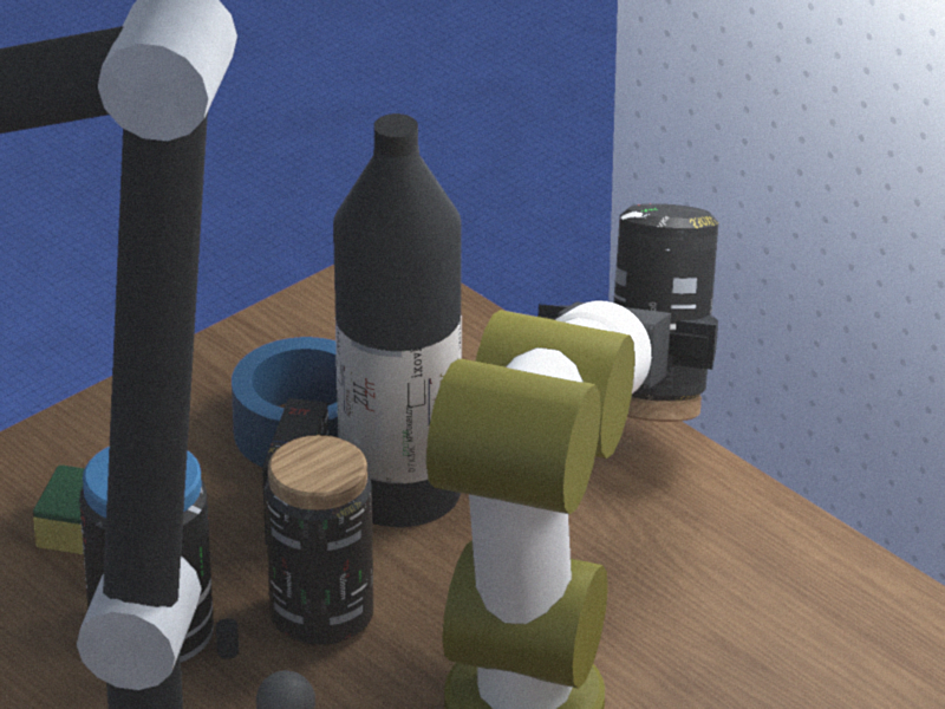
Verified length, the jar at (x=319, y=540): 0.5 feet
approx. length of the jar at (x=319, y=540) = 0.5 feet
